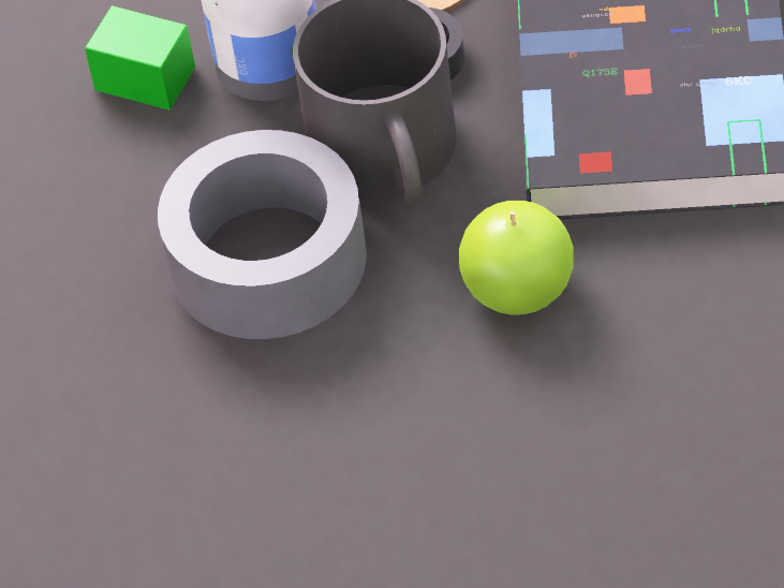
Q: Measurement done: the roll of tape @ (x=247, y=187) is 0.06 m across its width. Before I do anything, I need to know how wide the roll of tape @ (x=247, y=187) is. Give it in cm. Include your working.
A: Actual size = 6.0 cm, as given
There's nothing to calculate: the width is 6.0 cm.
